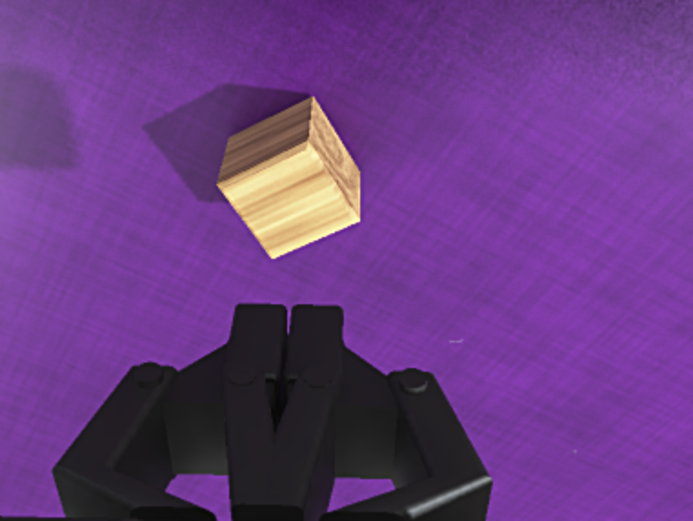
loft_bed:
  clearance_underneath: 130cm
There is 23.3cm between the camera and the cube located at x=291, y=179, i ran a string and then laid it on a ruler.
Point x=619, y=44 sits 23.9cm from the camera.
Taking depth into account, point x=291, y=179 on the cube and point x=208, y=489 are 18.9cm apart.
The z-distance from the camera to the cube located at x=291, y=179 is 23.3cm.
